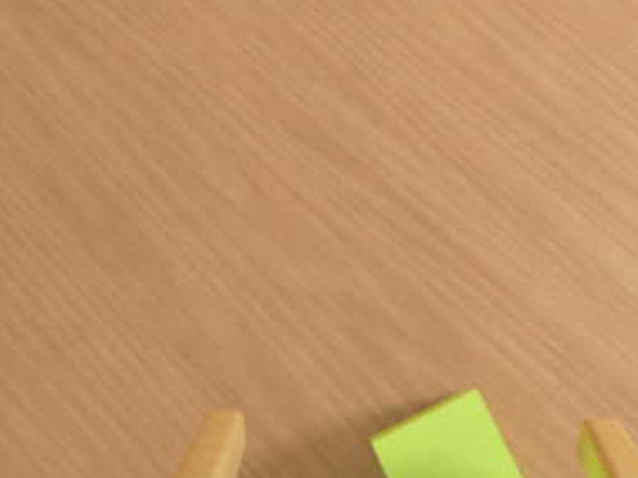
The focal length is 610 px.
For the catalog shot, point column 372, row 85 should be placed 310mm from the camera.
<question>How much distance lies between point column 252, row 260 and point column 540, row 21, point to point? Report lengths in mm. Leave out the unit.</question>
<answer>119</answer>
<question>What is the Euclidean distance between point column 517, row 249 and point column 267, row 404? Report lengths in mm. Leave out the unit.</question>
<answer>82</answer>
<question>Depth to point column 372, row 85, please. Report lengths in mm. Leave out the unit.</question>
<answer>186</answer>
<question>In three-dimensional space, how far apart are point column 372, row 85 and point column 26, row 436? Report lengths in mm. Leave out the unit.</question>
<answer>137</answer>
